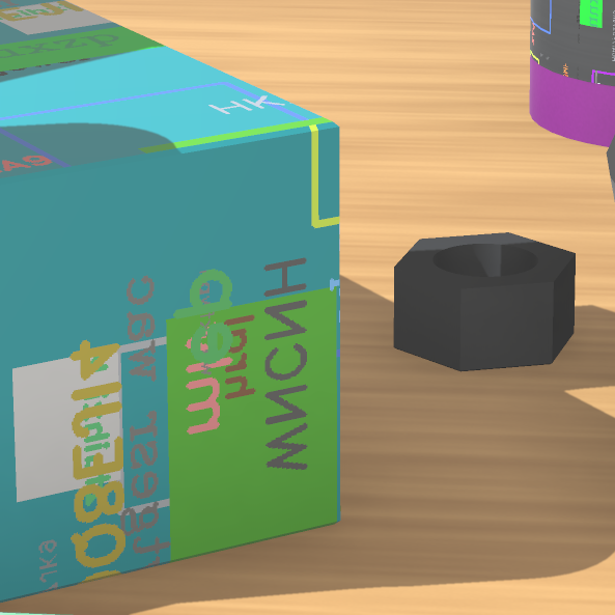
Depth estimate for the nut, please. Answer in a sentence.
Its depth is about 26.2 inches.
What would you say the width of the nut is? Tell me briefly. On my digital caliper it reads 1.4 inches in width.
1.4 inches wide.
